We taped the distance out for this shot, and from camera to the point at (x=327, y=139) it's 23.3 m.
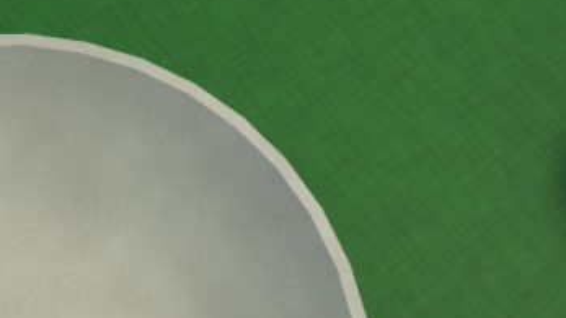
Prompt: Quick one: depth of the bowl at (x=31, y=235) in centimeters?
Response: Roughly 20.6 centimetres from the viewpoint.

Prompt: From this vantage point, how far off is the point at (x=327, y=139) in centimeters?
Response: I think there's been a mix-up: it looks like 23.3 centimetres, not 23.3 m.

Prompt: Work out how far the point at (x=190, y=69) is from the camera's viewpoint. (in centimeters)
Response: That's 23.5 centimetres.

